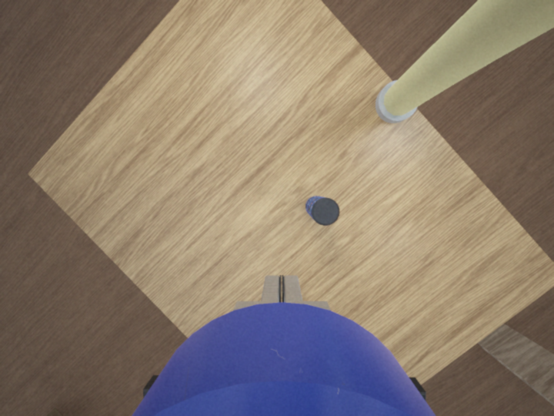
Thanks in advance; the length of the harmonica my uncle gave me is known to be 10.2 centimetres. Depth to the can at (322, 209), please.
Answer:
37.1 centimetres.
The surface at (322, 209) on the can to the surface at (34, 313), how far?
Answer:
205.8 centimetres.
